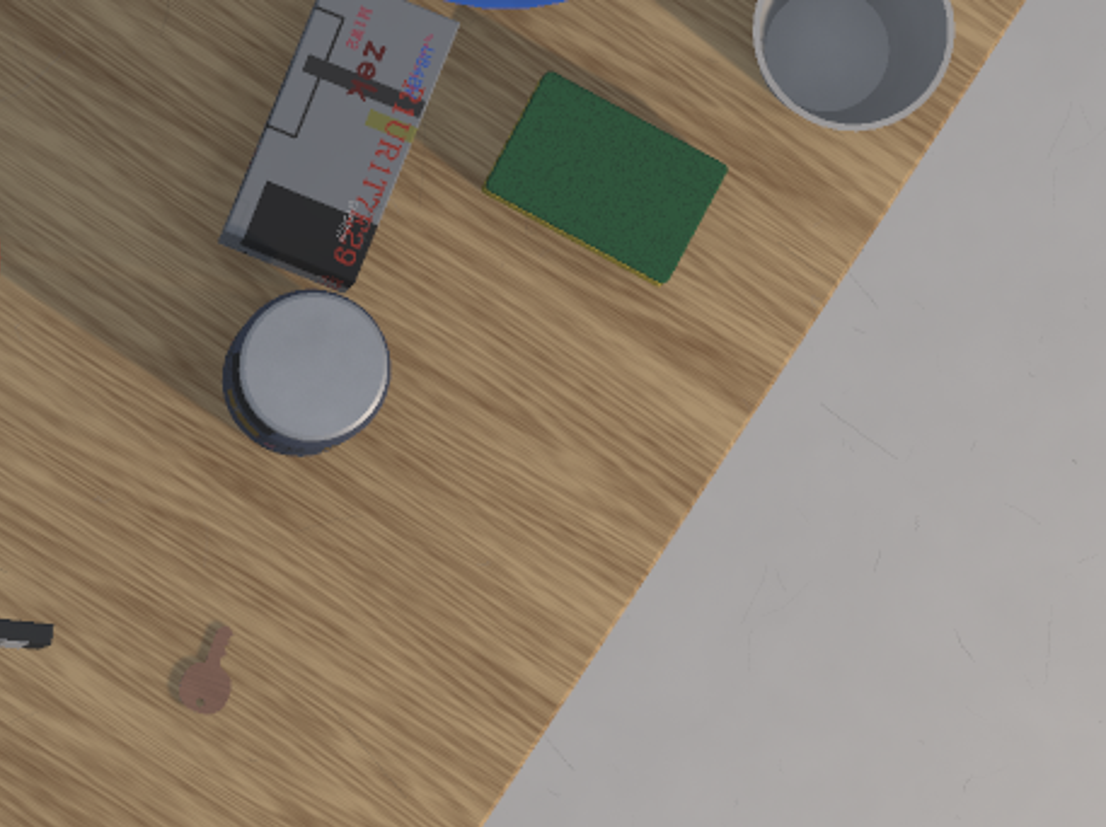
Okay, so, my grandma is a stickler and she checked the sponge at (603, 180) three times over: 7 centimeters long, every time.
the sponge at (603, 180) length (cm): 7
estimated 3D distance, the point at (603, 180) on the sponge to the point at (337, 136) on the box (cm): 10
